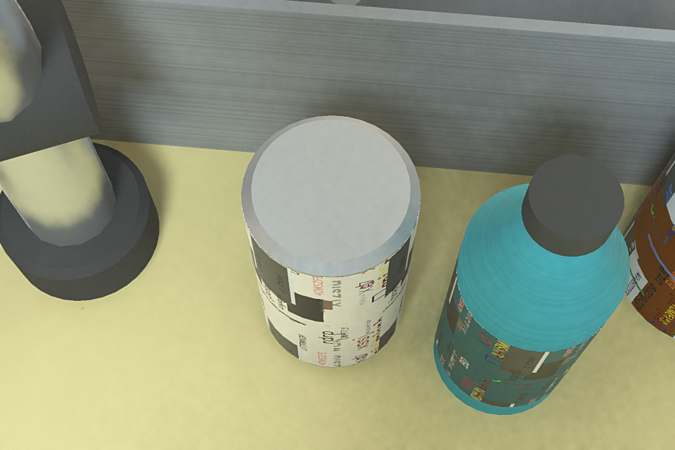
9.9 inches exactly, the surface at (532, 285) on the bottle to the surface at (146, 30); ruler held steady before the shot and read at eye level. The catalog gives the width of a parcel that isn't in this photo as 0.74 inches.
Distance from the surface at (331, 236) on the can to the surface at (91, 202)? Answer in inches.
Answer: 6.5
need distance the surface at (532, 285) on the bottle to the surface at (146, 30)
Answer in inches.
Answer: 9.9
